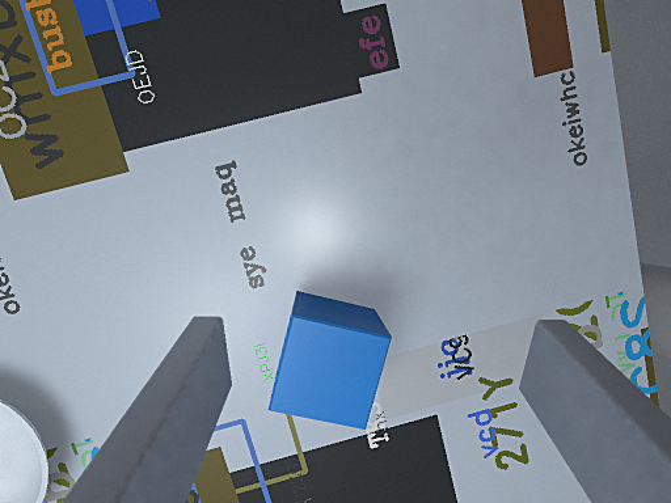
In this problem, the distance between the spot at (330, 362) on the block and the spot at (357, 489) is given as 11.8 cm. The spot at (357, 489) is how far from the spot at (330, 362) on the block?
11.8 cm.

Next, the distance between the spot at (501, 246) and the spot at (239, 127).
16.5 cm.

